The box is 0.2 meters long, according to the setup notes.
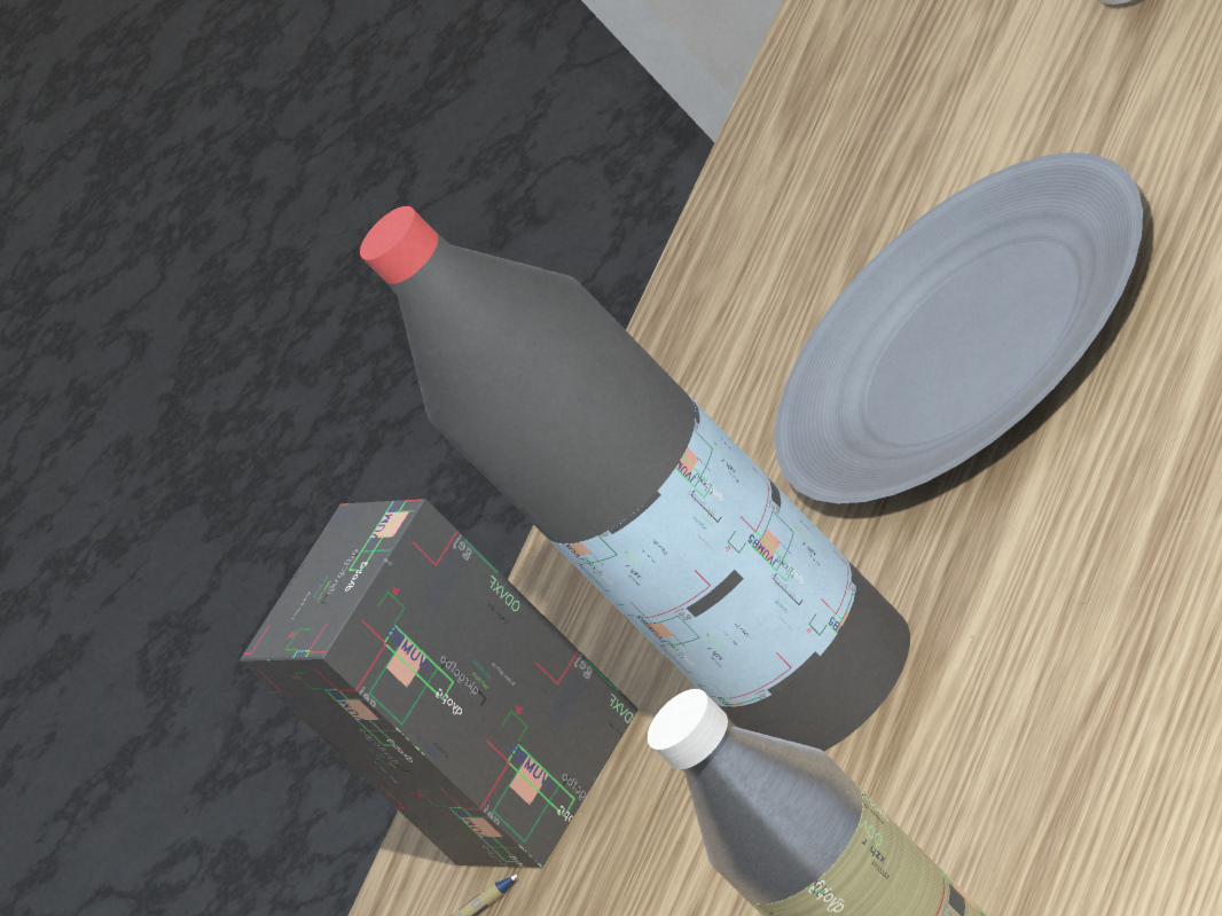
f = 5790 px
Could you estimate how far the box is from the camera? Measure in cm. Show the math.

Physical size ≈ 20.0 cm (from the question)
Edge pixels: (307, 556), (576, 810)
Apparent size = √((576 − 307)² + (810 − 556)²) = 370 px
Depth = focal length × physical size ÷ apparent size = 5790 × 20.0 ÷ 370 = 313.0 cm
